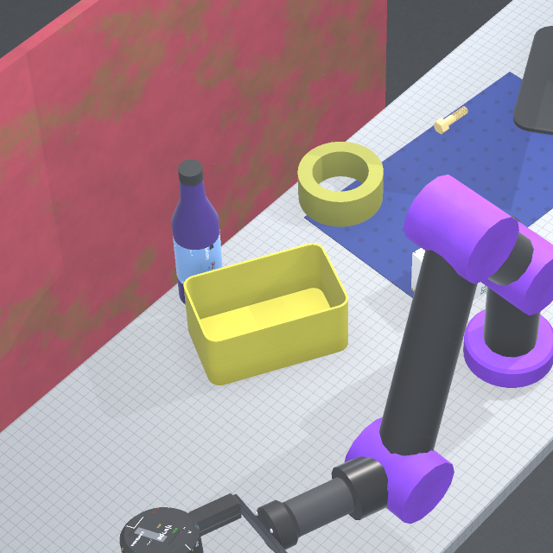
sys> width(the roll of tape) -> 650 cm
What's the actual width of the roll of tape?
650 cm can't be right. It looks like about 11 cm.

